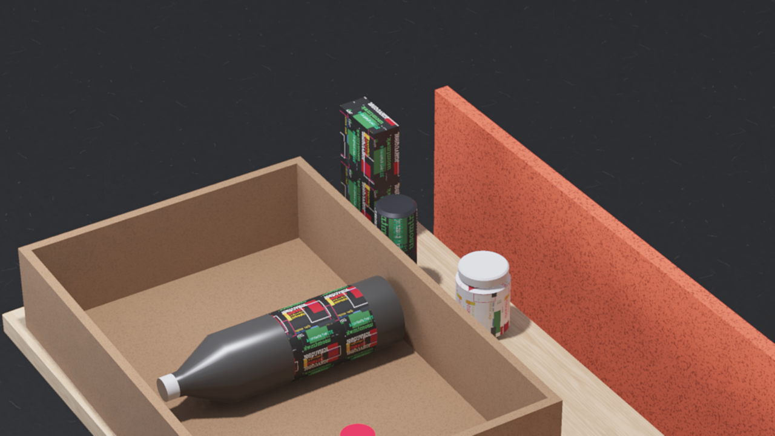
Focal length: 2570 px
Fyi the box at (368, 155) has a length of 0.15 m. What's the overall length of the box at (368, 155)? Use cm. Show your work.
Real size = 15.0 cm, as given
There's nothing to calculate: the length is 15.0 cm.
